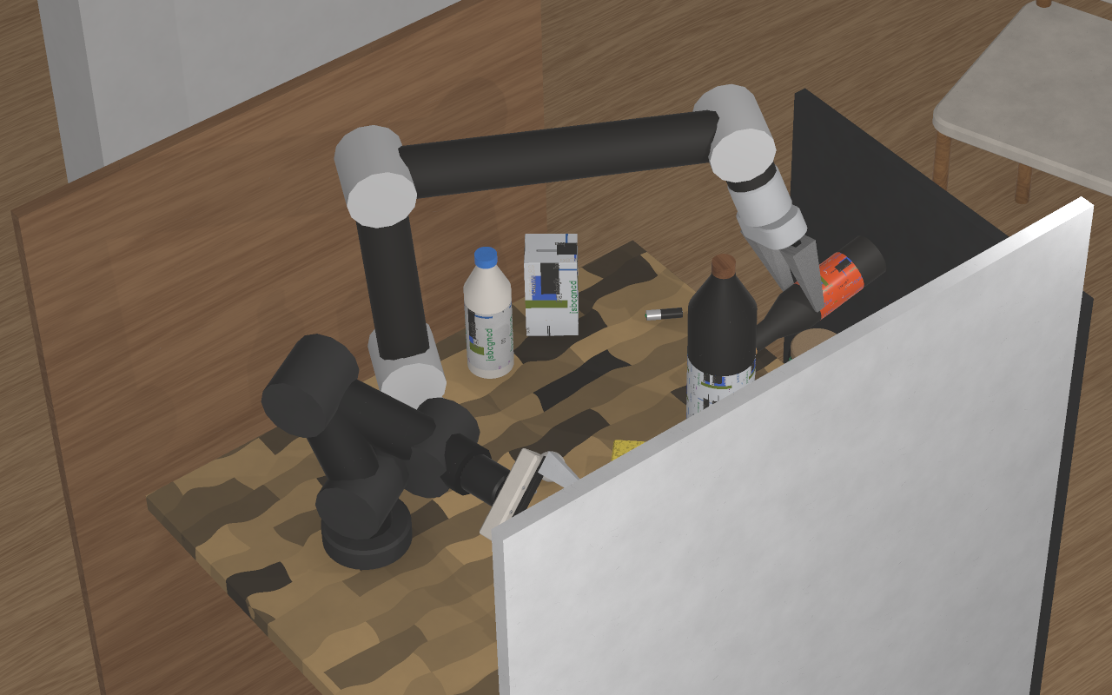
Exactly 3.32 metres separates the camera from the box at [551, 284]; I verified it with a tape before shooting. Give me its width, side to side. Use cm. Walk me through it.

Depth ≈ 332.0 cm, as given
Opposite edges: (525, 284), (578, 284)
Size in pixels = 578 − 525 = 53 px
Focal length ≈ 3020 px
Actual size = depth × size in pixels / focal length = 332.0 × 53 / 3020 = 5.8 cm
